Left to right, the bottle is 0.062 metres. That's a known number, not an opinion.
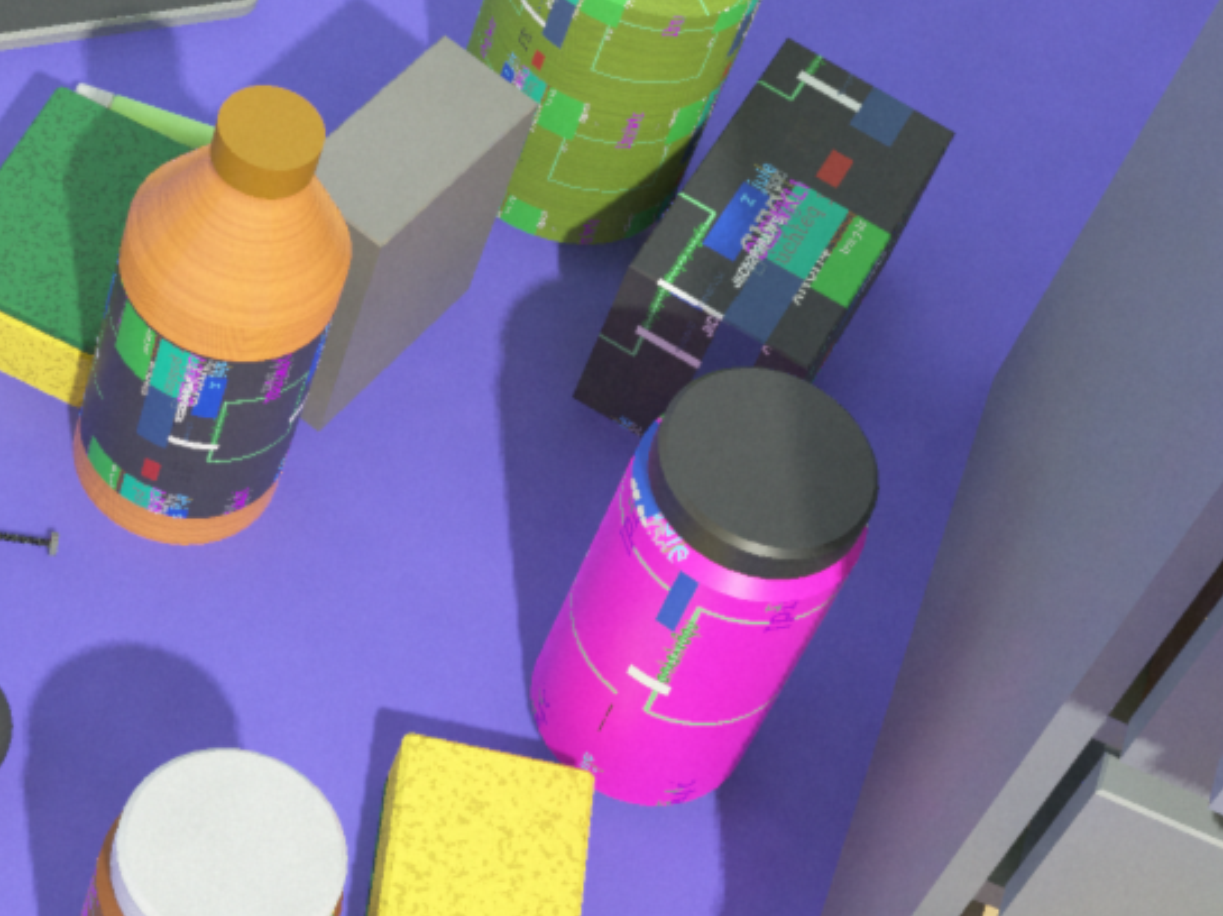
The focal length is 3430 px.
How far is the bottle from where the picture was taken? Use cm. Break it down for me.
Real size = 6.2 cm (your figure)
Edge pixels: (110, 285), (324, 342)
Size in pixels = sqrt((324 - 110)^2 + (342 - 285)^2) = 221 px
Distance from the camera = focal length * real size / size in pixels = 3430 * 6.2 / 221 = 96.2 cm
